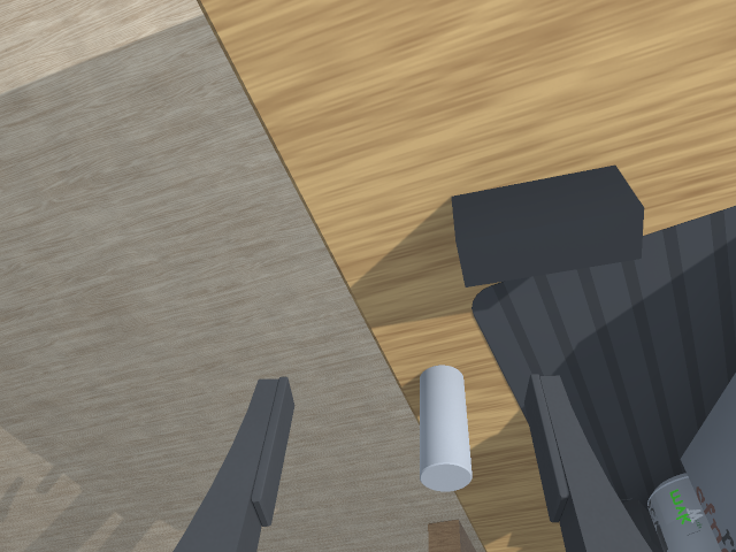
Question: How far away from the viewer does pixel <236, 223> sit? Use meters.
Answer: 1.195 metres

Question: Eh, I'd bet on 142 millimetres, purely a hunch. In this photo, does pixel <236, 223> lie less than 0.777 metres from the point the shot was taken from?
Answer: no

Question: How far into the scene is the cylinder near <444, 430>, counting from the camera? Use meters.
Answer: 0.207 metres

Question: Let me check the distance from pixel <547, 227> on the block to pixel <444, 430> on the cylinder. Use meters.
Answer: 0.098 metres

